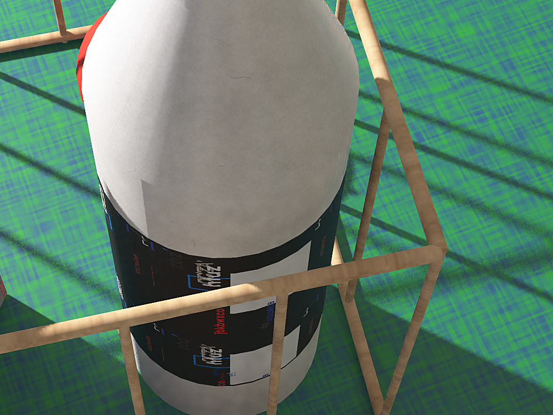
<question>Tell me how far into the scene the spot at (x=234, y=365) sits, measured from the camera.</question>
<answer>17.7 in.</answer>
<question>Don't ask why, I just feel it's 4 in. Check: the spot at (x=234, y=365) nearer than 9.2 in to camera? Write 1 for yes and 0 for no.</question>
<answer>0</answer>
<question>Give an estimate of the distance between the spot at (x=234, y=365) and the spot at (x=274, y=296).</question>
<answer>2.1 in.</answer>
